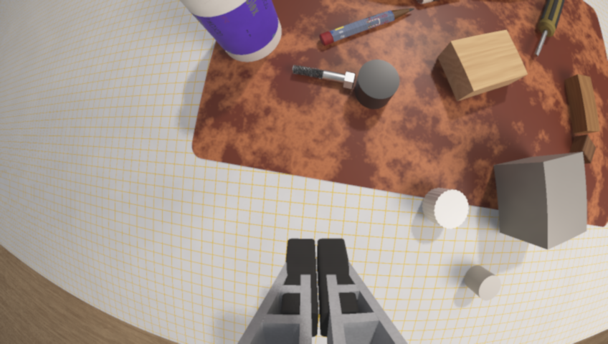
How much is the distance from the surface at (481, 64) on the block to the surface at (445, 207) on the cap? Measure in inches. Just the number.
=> 4.5
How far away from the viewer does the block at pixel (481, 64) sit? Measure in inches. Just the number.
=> 6.6
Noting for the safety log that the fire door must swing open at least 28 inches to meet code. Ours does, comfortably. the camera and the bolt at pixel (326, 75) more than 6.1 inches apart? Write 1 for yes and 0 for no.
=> 1
